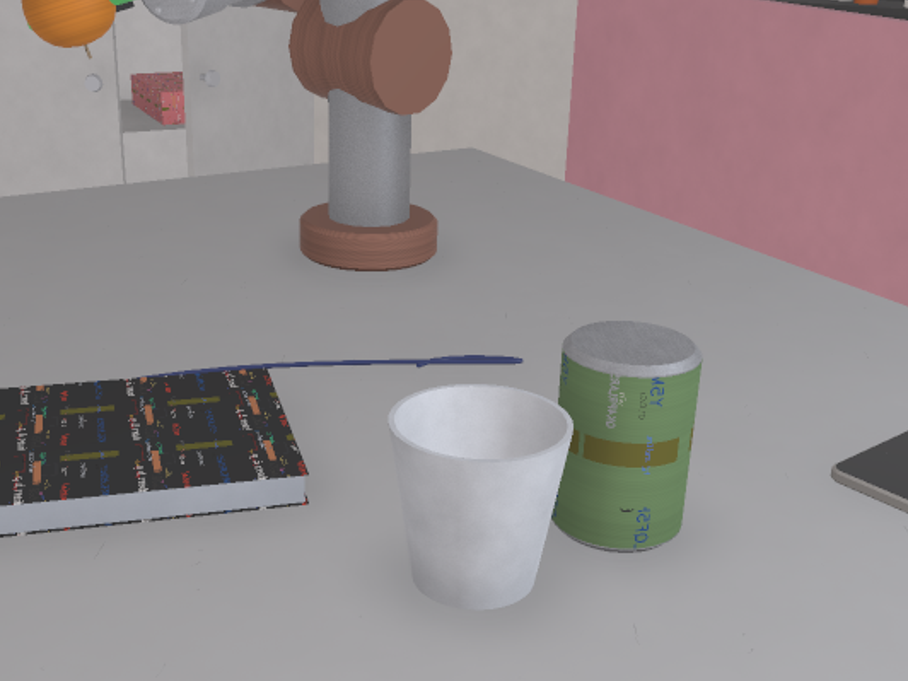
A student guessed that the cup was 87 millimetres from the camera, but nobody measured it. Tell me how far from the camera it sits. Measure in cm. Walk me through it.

True size ≈ 7.6 cm
Endpoints: (400, 496), (555, 496)
Size in pixels = 555 − 400 = 155 px
Focal length ≈ 1220 px
Distance = focal length × true size ÷ size in pixels = 1220 × 7.6 ÷ 155 = 59.8 cm
